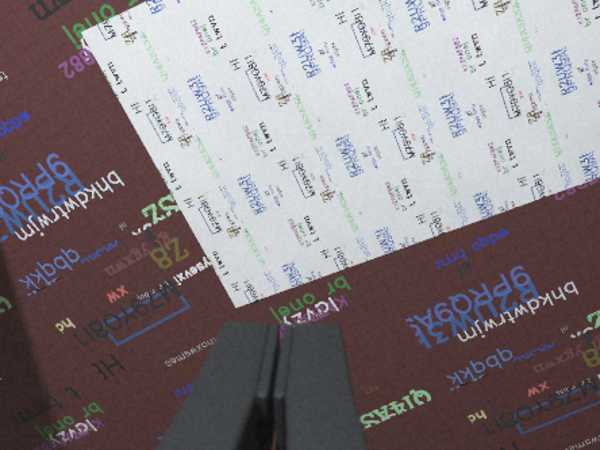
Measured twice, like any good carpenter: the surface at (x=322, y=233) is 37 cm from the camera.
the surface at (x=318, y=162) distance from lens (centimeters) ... 35
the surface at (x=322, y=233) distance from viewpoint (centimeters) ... 37
